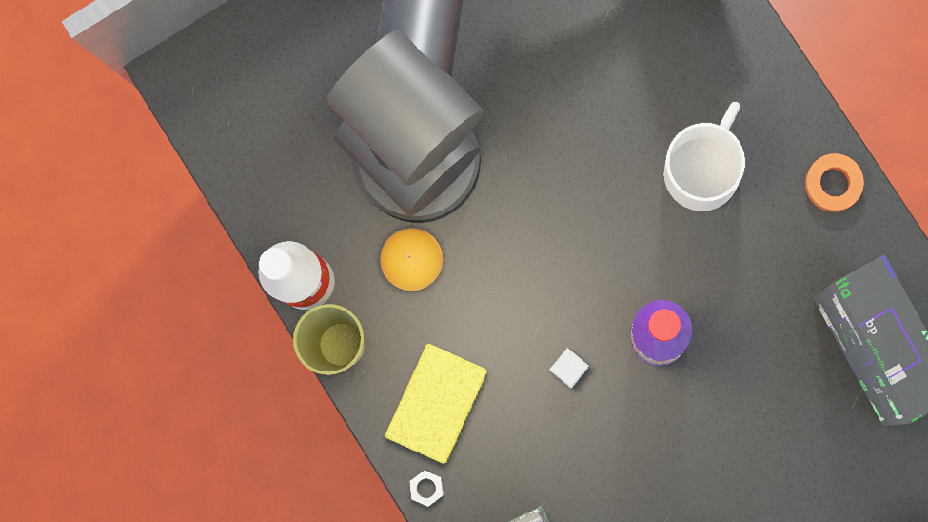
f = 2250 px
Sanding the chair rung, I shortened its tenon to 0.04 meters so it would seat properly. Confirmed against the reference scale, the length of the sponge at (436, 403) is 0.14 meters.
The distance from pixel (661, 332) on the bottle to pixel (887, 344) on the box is 0.29 meters.
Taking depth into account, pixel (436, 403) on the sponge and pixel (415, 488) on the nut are 0.12 meters apart.
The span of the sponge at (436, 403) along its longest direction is 0.14 meters.
